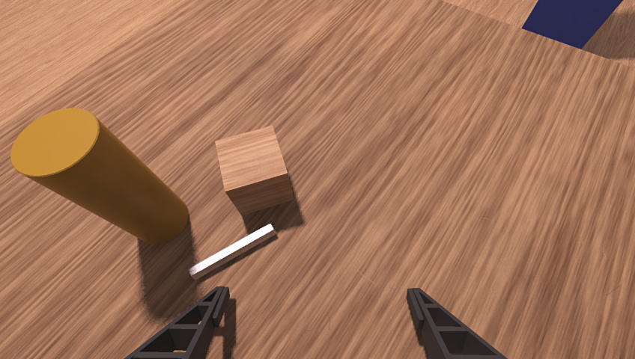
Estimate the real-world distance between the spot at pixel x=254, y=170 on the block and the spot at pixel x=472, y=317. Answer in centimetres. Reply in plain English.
Straight line: 12.7 cm.
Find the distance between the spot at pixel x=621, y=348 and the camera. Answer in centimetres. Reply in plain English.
It's 13.8 cm away.
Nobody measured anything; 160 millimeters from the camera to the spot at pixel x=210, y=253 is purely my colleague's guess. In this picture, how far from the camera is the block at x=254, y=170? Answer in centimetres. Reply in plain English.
15.2 cm.
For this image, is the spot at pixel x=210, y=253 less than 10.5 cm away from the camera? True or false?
False.
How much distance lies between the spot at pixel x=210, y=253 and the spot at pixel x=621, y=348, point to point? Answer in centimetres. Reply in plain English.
My estimate is 20 cm.
